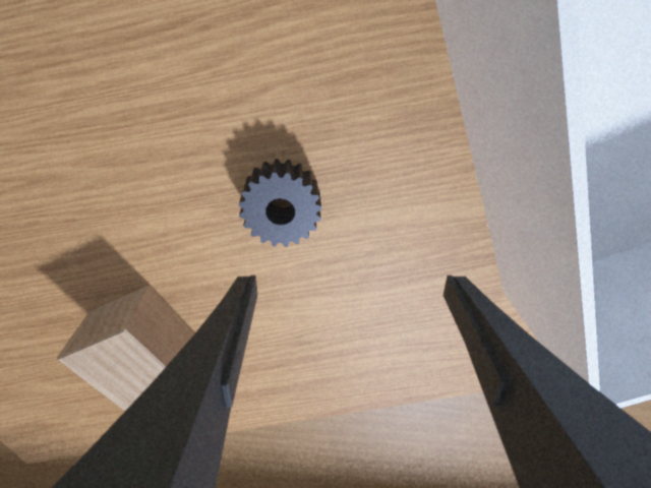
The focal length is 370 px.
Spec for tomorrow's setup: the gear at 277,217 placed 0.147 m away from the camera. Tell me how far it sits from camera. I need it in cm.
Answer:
Somewhere near 18.8 cm.
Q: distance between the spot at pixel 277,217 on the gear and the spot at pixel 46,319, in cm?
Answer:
It's about 16.5 cm.
